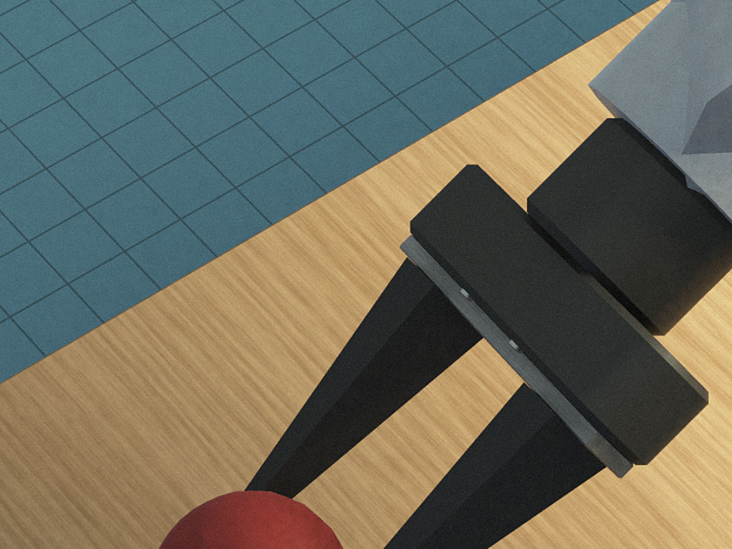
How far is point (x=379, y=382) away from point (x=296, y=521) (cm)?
Looks like 6.2 cm.
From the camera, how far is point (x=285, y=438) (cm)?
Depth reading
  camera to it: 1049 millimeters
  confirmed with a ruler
According to the information above, 104.9 cm.
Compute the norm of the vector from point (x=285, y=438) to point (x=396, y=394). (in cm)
It comes to 3.7 cm.
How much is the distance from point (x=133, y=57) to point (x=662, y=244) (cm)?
I get 119.3 cm.
